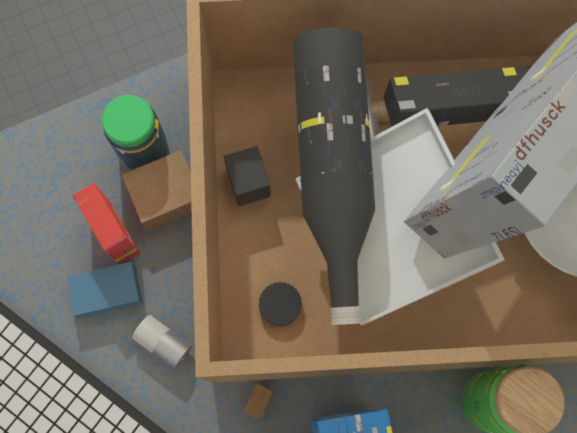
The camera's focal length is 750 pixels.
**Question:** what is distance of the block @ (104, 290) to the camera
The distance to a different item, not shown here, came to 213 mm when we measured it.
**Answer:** 854 mm.

